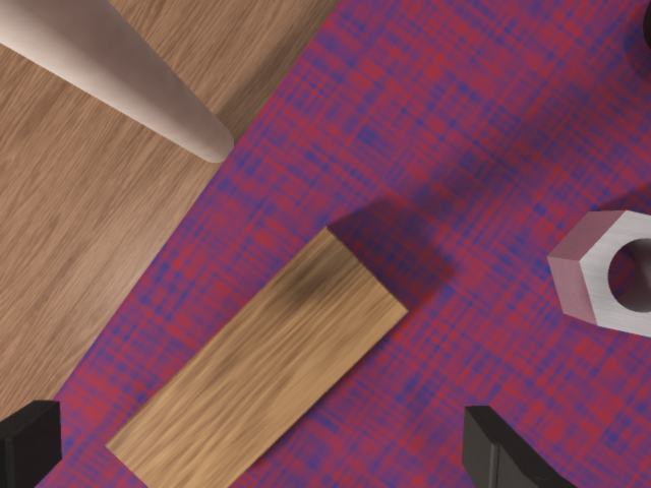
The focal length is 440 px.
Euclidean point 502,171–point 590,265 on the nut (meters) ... 0.044
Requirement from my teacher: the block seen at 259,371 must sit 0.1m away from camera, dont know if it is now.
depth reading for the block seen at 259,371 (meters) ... 0.142
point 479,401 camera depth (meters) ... 0.166
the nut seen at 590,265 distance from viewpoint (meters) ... 0.144
